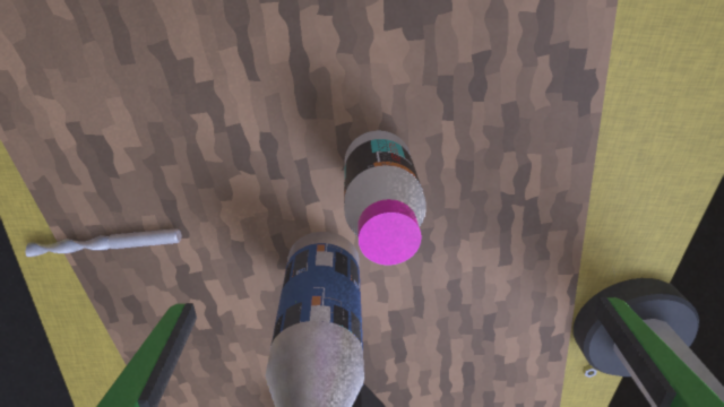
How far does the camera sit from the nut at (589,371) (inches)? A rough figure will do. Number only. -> 16
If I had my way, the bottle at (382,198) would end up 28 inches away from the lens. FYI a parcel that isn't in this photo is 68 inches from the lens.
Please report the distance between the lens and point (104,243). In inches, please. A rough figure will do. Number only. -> 12
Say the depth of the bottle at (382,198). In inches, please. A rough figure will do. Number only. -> 8
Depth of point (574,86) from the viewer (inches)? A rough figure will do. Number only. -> 11
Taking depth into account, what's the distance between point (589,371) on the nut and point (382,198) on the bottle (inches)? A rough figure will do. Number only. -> 12
